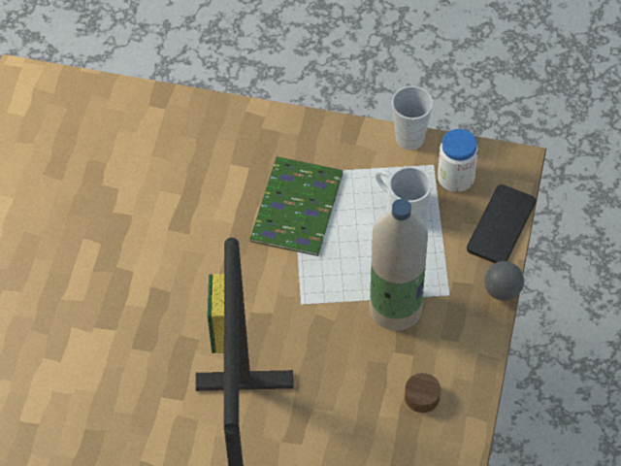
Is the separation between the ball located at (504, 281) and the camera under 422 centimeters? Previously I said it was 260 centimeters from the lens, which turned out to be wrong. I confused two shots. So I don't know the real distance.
Yes.
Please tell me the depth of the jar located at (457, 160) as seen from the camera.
302 centimeters.
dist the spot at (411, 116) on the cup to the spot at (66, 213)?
63 centimeters.
